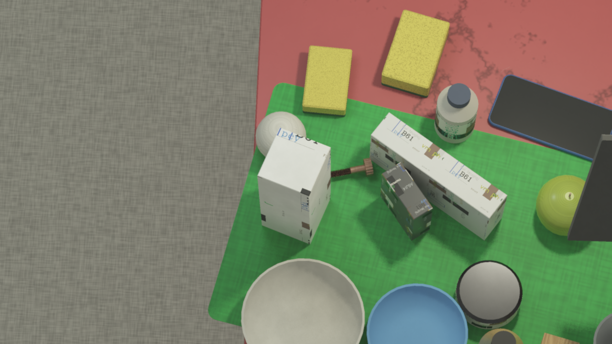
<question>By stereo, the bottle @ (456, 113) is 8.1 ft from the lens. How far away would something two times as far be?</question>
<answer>16.2 ft</answer>
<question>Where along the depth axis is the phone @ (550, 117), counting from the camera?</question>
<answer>approx. 8.3 ft</answer>
